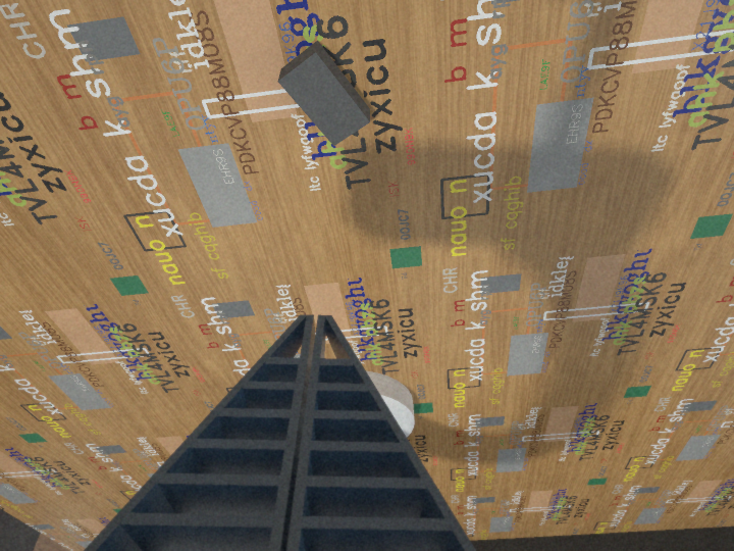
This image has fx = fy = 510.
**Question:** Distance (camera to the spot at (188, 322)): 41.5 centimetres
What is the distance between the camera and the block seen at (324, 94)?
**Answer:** 26.3 centimetres.

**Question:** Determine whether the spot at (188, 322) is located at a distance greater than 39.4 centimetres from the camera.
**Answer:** Yes.

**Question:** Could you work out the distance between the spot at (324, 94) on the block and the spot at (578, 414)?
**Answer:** 42.5 centimetres.

